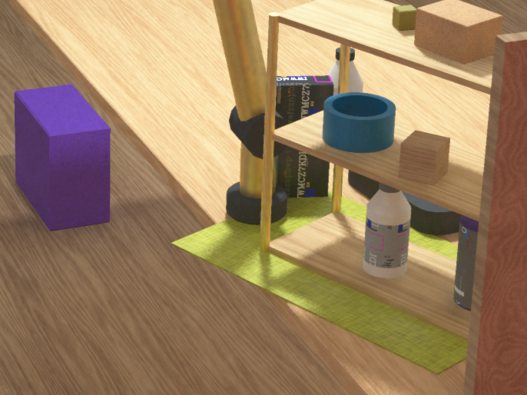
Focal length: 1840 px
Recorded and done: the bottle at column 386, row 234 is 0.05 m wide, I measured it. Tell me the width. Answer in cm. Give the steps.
Real span = 5.0 cm (from the question)
No estimate is needed, so the answer is 5.0 cm.
